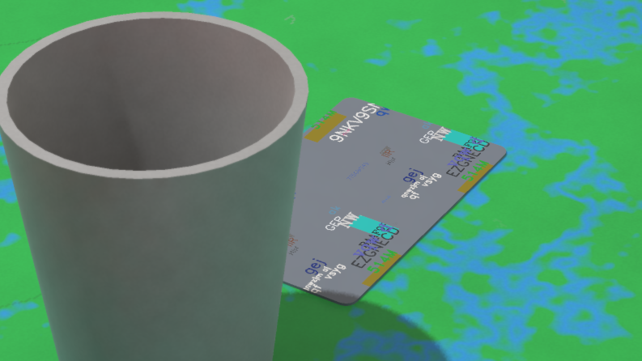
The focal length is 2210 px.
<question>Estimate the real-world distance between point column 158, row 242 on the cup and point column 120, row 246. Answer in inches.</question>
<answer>around 0.3 inches</answer>
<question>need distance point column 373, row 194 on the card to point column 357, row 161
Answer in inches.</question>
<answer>around 0.7 inches</answer>
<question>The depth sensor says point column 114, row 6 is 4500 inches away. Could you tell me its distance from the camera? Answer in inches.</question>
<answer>I think there's been a mix-up: it looks like 27.3 inches, not 4500 inches.</answer>
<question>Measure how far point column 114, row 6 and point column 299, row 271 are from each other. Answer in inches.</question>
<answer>around 6 inches</answer>
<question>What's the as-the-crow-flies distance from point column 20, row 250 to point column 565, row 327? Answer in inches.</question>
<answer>around 5.7 inches</answer>
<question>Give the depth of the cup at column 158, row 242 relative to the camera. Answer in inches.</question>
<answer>around 18.7 inches</answer>
